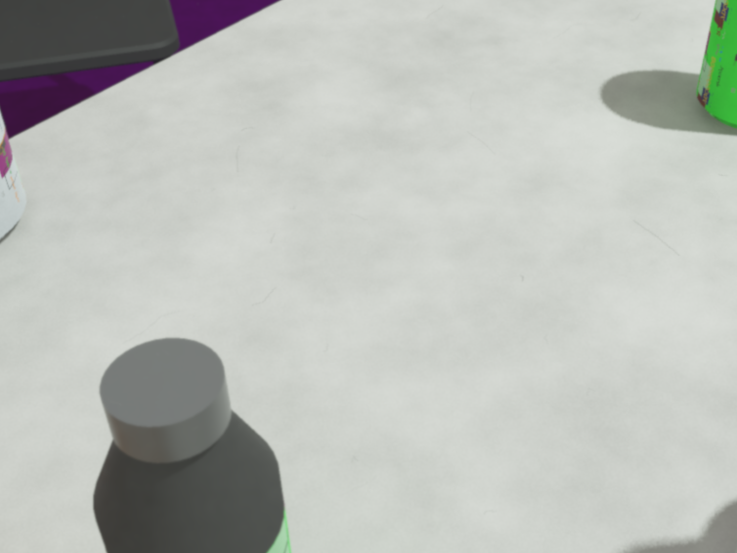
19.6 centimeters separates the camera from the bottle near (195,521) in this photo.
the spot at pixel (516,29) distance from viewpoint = 52.6 centimeters
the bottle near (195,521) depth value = 19.6 centimeters
